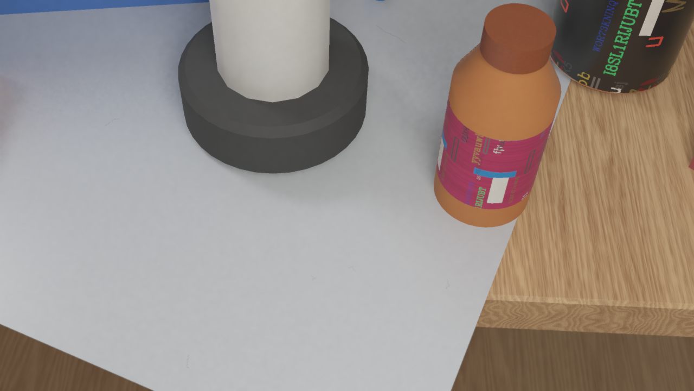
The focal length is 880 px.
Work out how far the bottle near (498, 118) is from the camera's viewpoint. Estimated at 0.377 meters.
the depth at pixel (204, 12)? 0.53 meters or so.
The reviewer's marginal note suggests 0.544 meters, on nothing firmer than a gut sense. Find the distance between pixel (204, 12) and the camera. 0.53 meters.
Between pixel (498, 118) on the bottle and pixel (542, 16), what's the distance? It comes to 0.047 meters.
